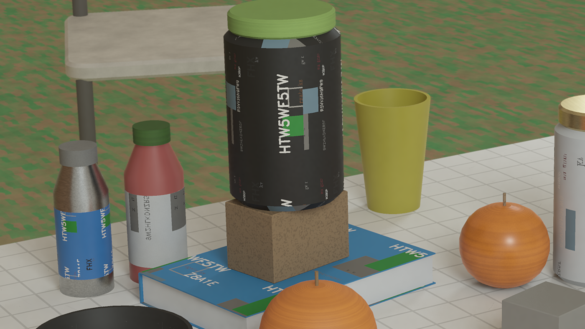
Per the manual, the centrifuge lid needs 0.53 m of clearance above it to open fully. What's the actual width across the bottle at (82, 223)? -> approximately 0.04 m
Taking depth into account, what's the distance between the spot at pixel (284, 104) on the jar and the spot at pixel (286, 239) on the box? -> approximately 0.11 m
